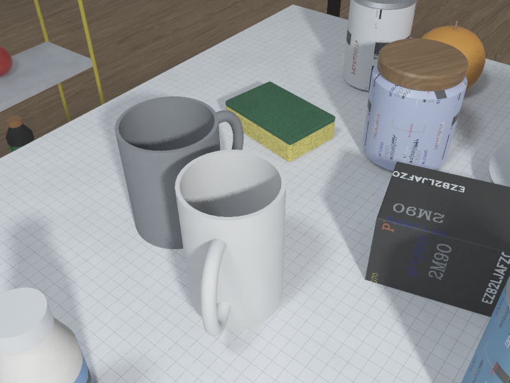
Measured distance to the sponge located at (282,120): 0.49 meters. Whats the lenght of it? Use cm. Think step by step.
Distance ≈ 49.0 cm (given)
Edge pixels: (234, 97), (321, 144)
Apparent size = √((321 − 234)² + (144 − 97)²) = 99 px
Focal length ≈ 530 px
True size = distance × apparent size / focal length = 49.0 × 99 / 530 = 9.2 cm
